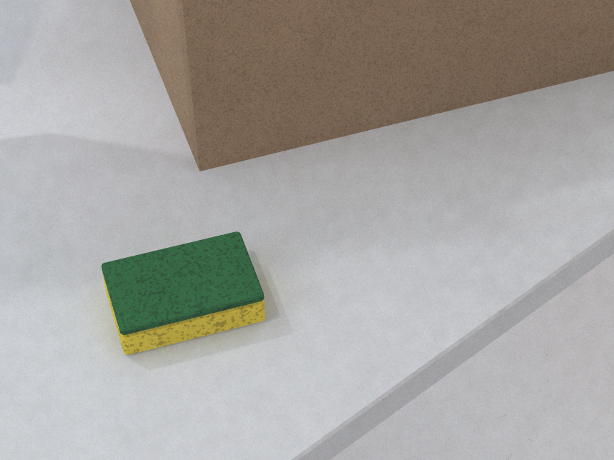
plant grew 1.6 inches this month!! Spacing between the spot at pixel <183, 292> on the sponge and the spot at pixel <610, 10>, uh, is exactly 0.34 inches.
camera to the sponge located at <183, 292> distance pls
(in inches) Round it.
Approx. 41 inches.
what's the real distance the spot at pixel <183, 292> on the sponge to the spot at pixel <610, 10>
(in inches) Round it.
It looks closer to 17 inches, so I'd double-check that 0.34 inches.
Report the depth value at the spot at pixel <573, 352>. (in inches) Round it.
Approx. 77 inches.
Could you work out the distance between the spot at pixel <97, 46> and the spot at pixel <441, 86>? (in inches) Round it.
Approx. 12 inches.
